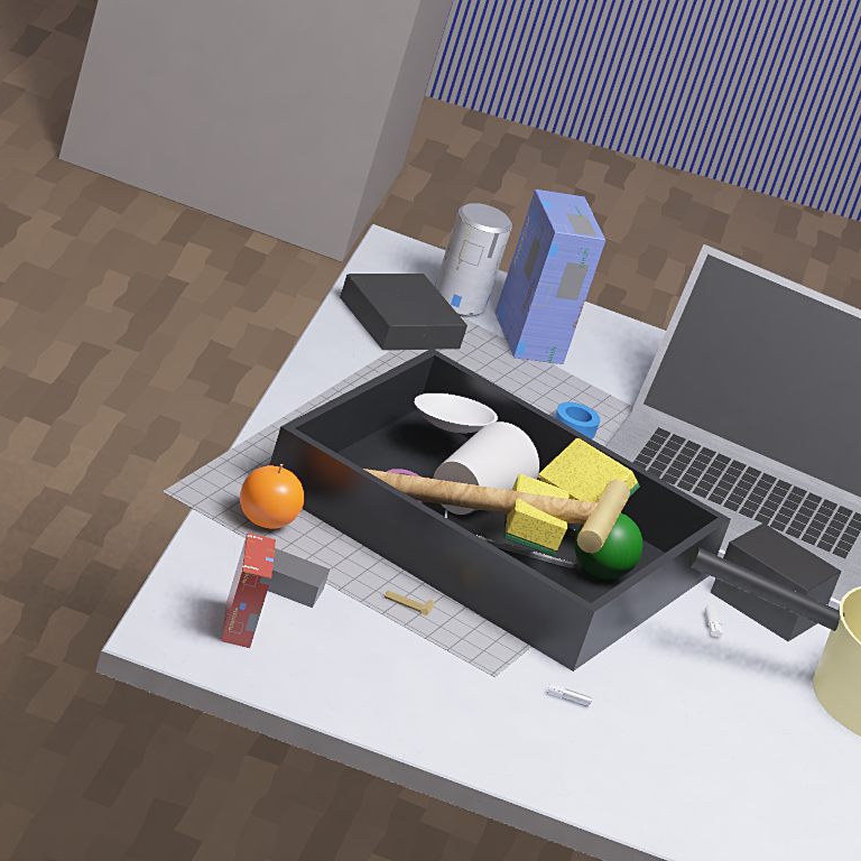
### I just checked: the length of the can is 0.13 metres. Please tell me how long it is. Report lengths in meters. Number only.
0.13

